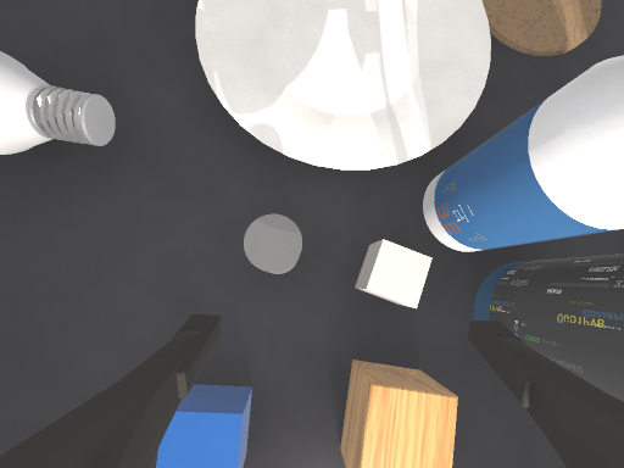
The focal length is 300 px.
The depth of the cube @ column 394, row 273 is 153mm.
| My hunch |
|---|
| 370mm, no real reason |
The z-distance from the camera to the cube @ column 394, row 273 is 153mm.
